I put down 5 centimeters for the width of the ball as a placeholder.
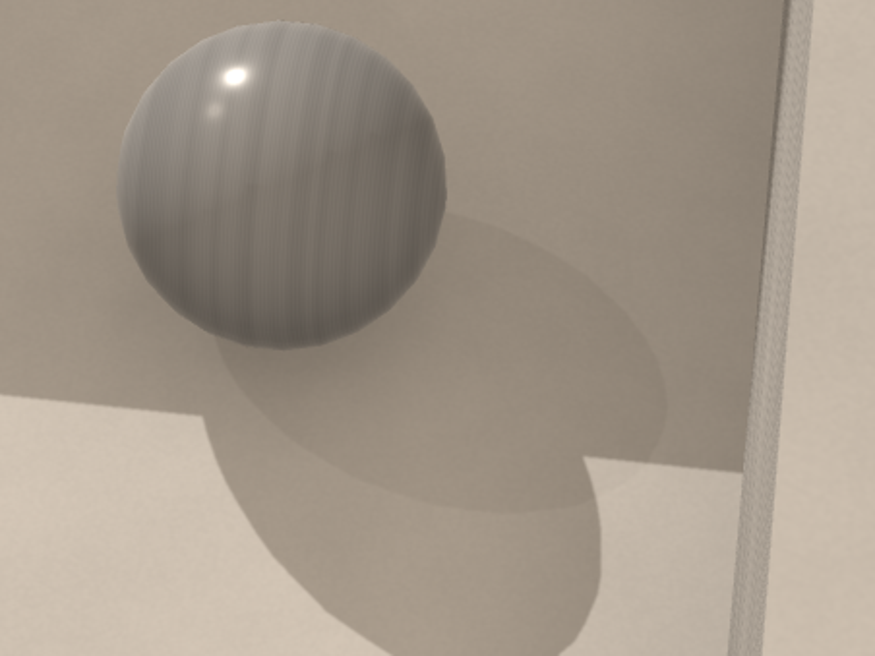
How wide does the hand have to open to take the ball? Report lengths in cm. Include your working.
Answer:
Depth ≈ 42.1 cm
Endpoints: (117, 185), (446, 185)
Size in the image = 446 - 117 = 329 px
Focal length ≈ 3550 px
True size = depth × size in the image / focal length = 42.1 × 329 / 3550 = 3.9 cm
